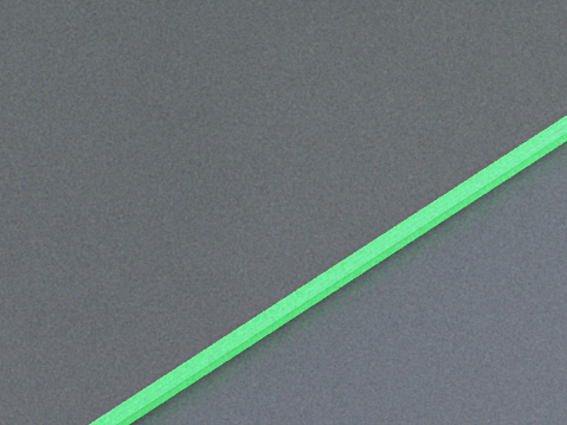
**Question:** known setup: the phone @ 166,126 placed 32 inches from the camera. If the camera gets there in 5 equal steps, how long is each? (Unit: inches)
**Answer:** 6.4 inches

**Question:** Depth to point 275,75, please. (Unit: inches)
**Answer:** 32.1 inches

